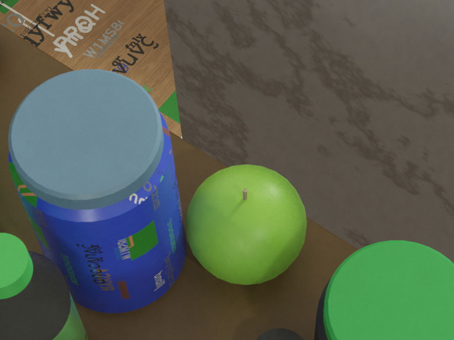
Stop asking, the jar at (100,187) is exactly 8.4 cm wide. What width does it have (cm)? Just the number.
8.4

